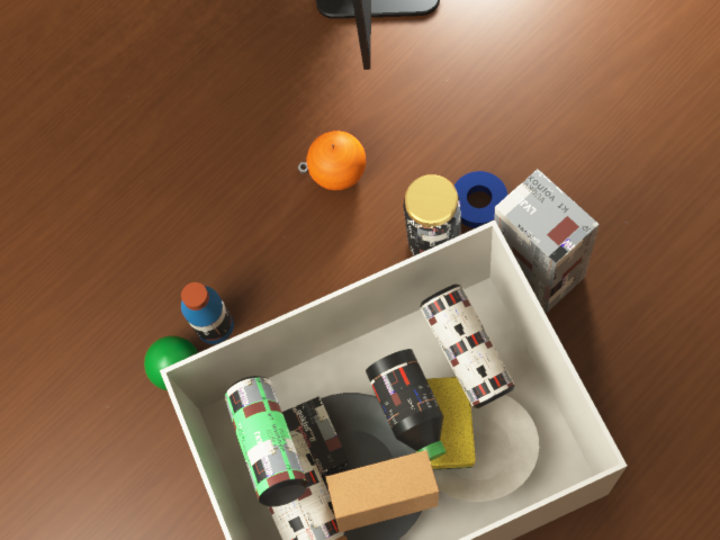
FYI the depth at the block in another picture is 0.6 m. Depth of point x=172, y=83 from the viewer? 1.57 m
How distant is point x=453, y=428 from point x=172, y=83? 0.62 m
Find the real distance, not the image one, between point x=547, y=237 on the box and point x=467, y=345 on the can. 0.15 m
